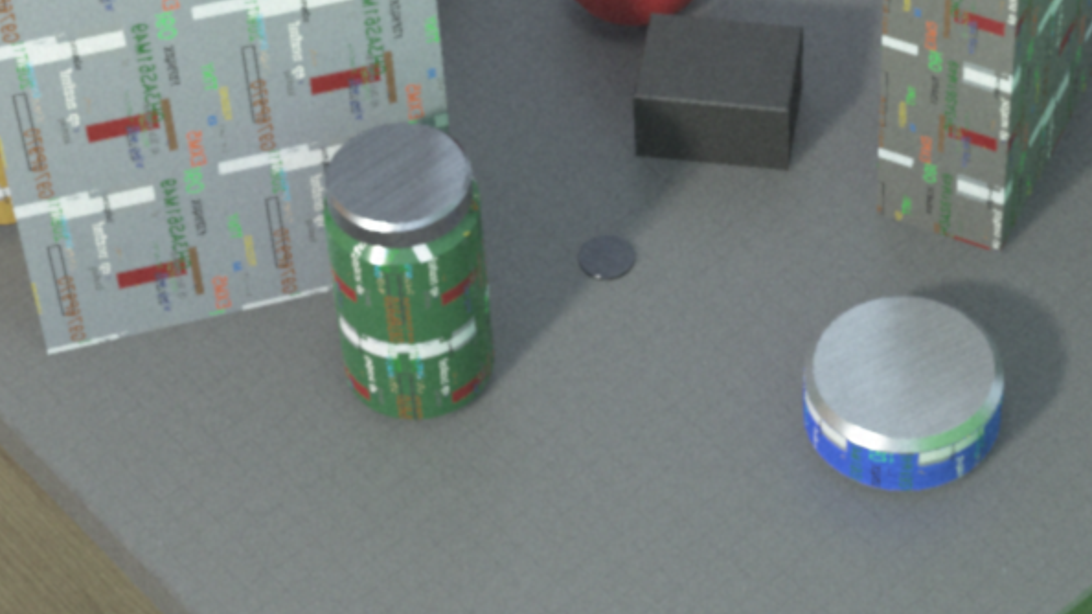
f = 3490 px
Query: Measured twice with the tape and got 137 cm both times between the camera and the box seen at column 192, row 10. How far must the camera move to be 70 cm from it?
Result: That comes to 67 cm.
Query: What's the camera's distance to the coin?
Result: Seen from the camera, the coin lies at a depth of 152 cm.
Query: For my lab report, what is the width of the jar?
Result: Edge to edge, the jar spans 6 cm.
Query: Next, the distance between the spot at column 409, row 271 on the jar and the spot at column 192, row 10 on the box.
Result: The spot at column 409, row 271 on the jar and the spot at column 192, row 10 on the box are 13 cm apart.
